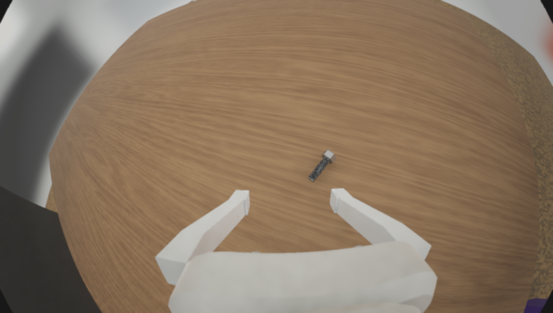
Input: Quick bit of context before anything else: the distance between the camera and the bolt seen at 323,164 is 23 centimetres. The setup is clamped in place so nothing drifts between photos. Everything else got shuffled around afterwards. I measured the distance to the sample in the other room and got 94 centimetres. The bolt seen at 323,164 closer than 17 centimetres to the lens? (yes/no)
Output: No.
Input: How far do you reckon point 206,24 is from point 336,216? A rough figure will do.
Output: Approximately 75 centimetres.
